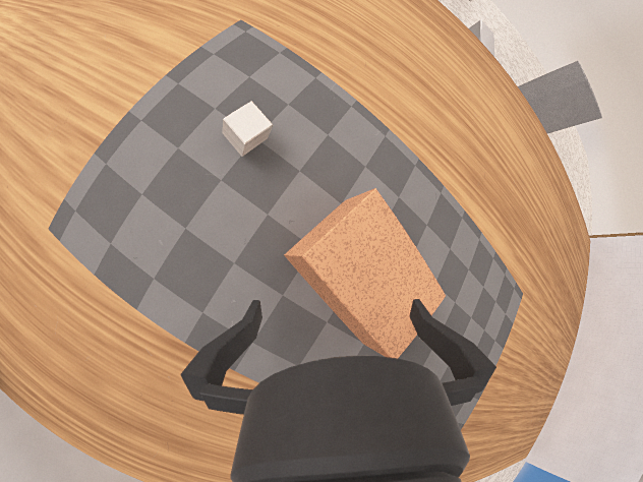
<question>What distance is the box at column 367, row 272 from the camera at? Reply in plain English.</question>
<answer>The depth of the box at column 367, row 272 is 15.5 cm.</answer>
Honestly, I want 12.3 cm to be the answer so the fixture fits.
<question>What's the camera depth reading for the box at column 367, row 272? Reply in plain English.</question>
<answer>The box at column 367, row 272 is at a depth of 15.5 cm.</answer>
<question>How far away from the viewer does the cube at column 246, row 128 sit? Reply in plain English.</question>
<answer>The camera is separated from the cube at column 246, row 128 by 15.2 cm.</answer>
